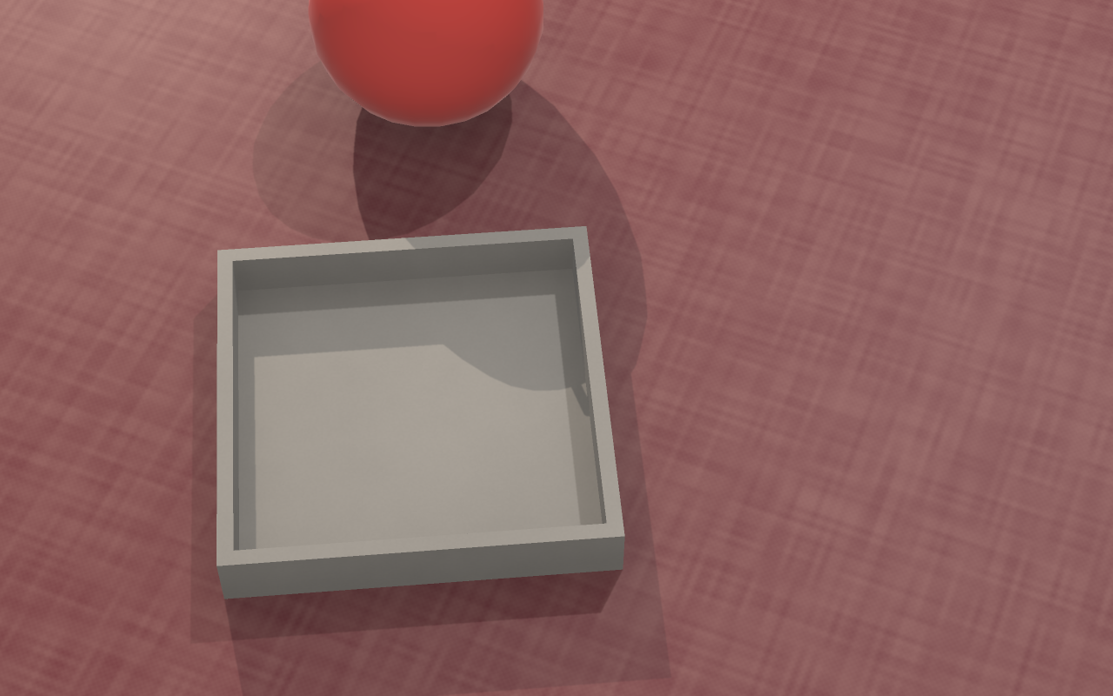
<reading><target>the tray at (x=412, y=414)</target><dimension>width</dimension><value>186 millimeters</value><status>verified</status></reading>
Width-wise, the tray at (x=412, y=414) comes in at 186 millimeters.
